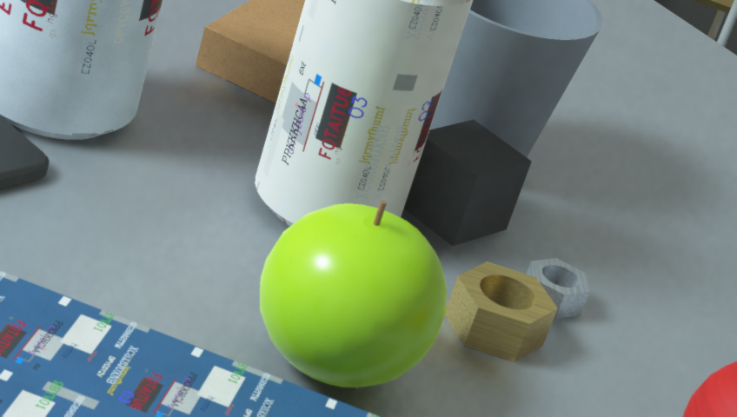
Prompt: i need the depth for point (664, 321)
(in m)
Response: 0.817

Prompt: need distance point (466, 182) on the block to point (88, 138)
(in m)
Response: 0.171

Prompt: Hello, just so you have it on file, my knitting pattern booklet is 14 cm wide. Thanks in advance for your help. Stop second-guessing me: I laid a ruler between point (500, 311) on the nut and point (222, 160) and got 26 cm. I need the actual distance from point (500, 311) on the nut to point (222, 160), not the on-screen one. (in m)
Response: 0.26

